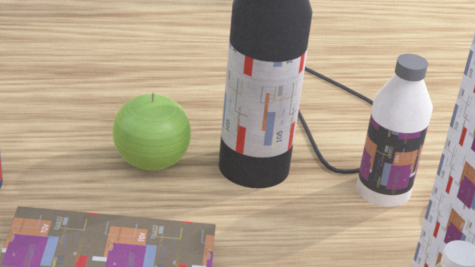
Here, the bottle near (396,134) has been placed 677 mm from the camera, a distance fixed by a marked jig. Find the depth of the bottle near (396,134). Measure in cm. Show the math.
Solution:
Distance from the camera = 67.7 cm (your figure)
There's nothing to calculate: the depth is 67.7 cm.
